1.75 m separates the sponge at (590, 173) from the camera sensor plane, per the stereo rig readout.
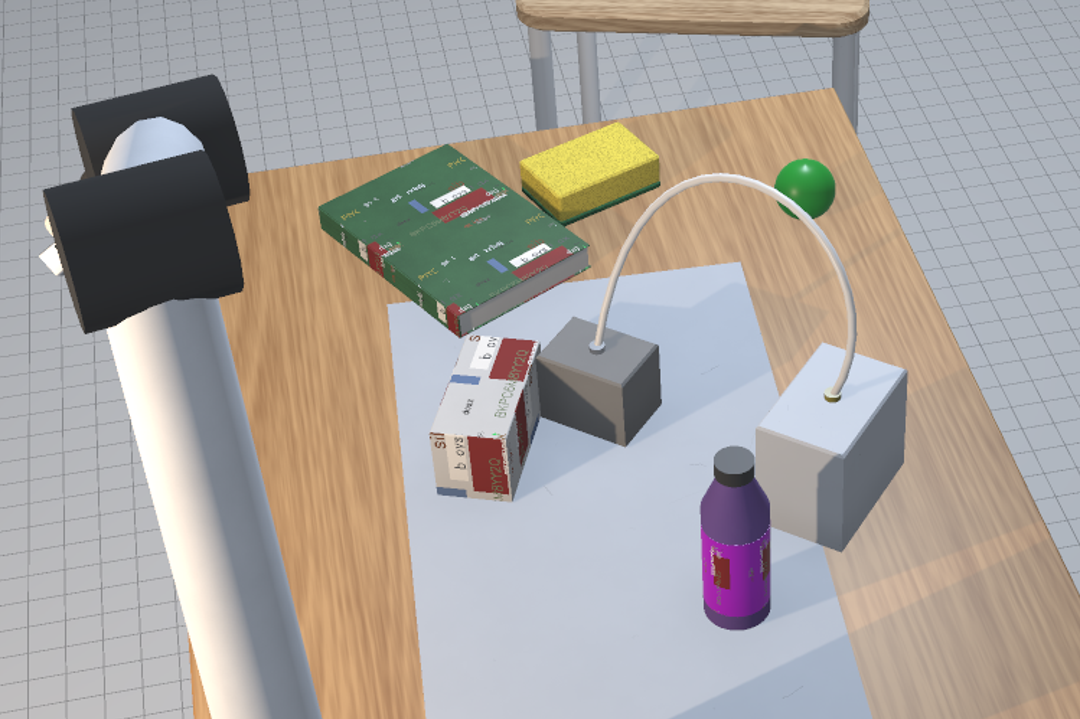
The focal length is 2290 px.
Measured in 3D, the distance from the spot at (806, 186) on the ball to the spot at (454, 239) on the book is 0.27 m.
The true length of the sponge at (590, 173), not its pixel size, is 0.1 m.
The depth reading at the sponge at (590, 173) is 1.75 m.
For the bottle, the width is 0.04 m.
